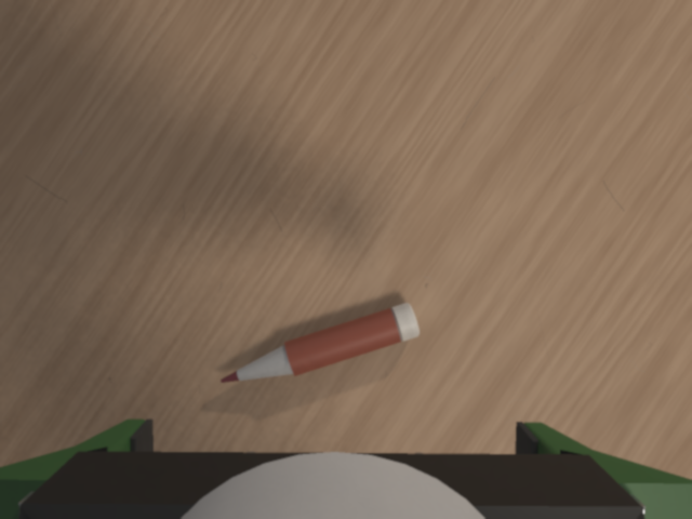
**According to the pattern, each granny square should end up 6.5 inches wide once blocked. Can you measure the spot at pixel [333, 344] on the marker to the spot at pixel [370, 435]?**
That's roughly 2.1 inches.

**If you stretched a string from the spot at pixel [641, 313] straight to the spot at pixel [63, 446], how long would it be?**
It's about 11.1 inches.

